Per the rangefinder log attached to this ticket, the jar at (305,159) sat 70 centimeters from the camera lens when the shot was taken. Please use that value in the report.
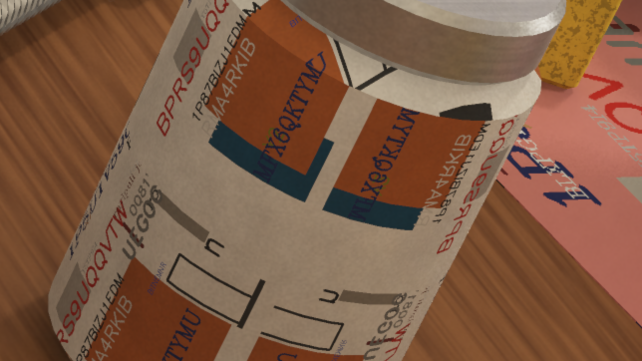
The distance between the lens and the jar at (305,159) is 70 centimeters.
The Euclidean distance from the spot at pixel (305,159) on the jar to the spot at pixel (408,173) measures 1.8 centimeters.
